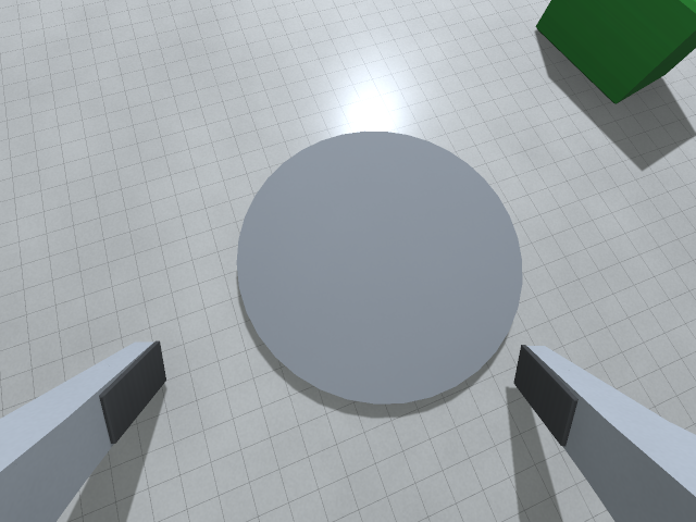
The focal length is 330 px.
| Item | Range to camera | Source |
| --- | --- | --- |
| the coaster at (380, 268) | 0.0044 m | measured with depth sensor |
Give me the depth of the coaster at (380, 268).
About 0.106 m, going by the photo. Is 0.0044 m a typo?
